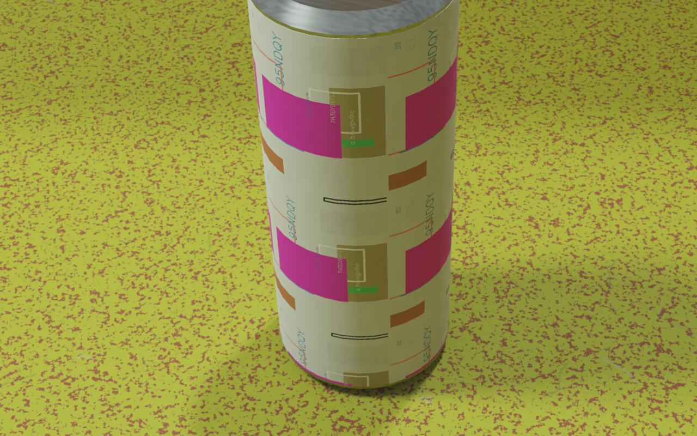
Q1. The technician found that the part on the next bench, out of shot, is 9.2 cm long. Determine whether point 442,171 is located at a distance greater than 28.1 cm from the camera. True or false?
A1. True.

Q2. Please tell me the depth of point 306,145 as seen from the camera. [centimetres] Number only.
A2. 31.5

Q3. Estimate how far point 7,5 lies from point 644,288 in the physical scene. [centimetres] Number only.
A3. 30.6

